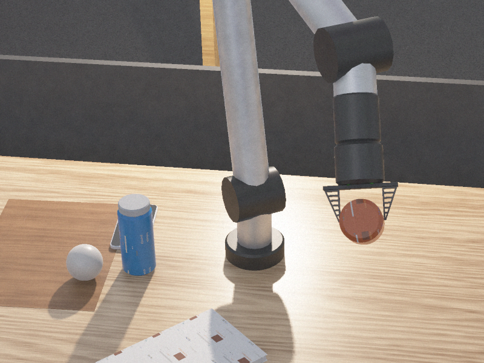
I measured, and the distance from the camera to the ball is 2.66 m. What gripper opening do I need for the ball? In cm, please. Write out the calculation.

Distance from the camera ≈ 266.0 cm (from the question)
Edges: (71, 249), (97, 275)
Apparent size = √((97 - 71)² + (275 - 249)²) = 37 px
Focal length ≈ 1280 px
Real size = distance from the camera × apparent size / focal length = 266.0 × 37 / 1280 = 7.7 cm
